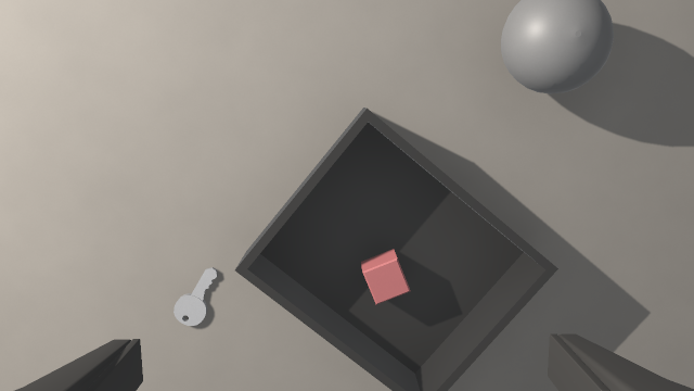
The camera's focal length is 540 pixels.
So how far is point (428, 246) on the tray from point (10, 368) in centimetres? 27.9 cm
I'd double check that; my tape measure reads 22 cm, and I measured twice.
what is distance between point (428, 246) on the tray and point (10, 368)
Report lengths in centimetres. 22 cm
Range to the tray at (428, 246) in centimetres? 26.6 cm
